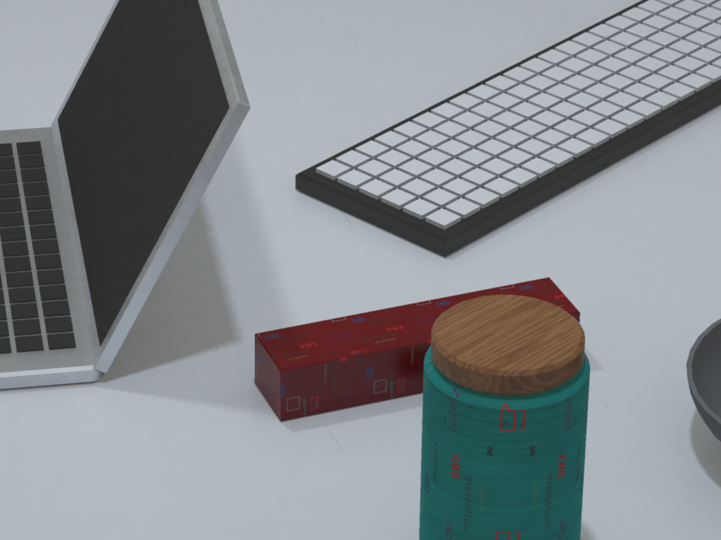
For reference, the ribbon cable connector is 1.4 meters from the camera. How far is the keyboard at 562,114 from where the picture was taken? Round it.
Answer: 2.1 meters
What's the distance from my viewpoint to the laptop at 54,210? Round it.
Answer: 2 meters
